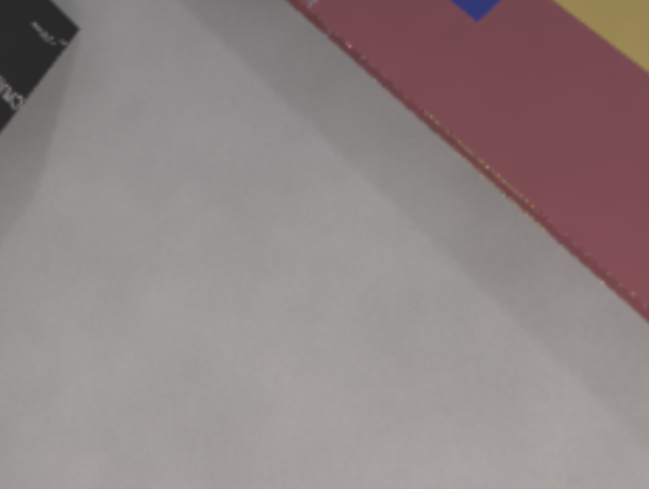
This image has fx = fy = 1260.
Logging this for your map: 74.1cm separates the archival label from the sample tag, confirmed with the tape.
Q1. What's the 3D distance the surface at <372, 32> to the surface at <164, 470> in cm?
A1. 9.2cm

